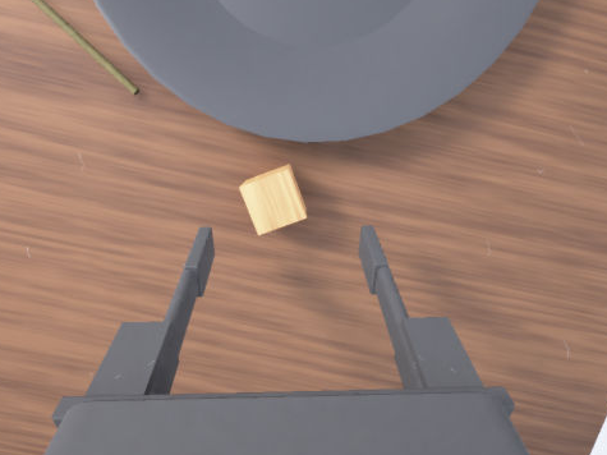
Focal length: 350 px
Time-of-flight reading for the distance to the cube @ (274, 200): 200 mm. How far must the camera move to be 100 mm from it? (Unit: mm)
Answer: That comes to 100 mm.
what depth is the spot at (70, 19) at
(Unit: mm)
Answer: It's 198 mm away.
